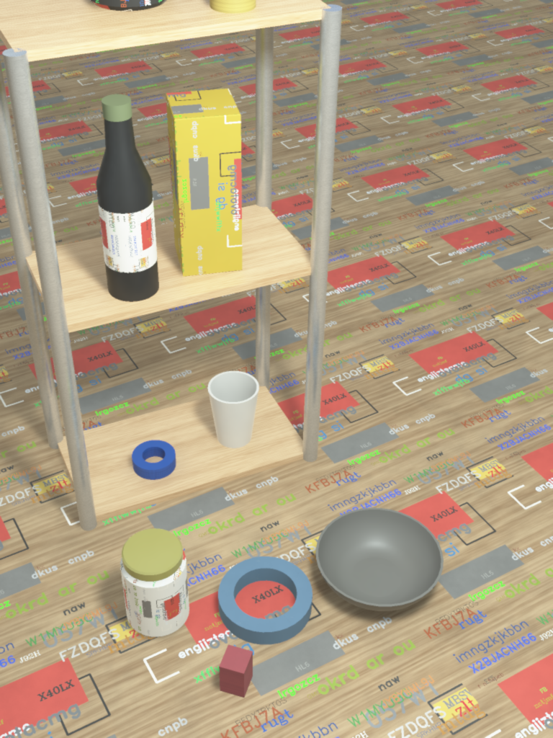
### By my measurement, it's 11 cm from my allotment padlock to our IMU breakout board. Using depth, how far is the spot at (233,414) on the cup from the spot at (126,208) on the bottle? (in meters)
0.385 metres

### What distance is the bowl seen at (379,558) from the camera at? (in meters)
1.237 metres

